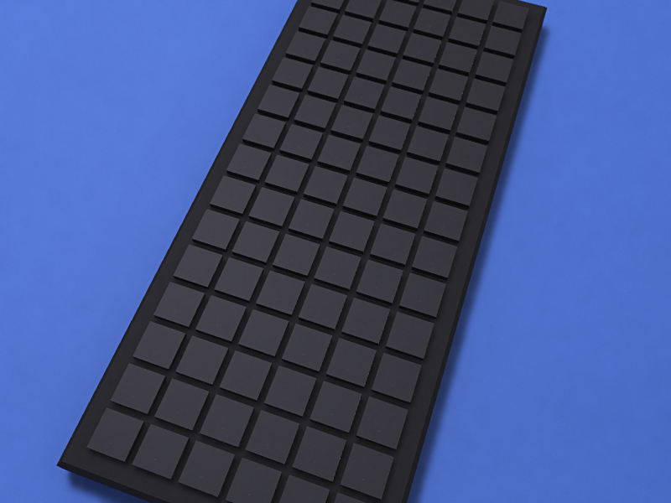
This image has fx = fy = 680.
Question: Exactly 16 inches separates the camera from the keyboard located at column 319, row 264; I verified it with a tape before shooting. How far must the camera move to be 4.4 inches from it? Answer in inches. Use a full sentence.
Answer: Going by the figure you gave, it's 11.6 inches.

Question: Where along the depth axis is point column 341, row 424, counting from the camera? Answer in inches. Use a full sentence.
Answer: Seen from the camera, point column 341, row 424 lies at a depth of 14.1 inches.

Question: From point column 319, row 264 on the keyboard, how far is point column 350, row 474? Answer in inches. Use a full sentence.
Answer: Point column 319, row 264 on the keyboard and point column 350, row 474 are 4.8 inches apart.

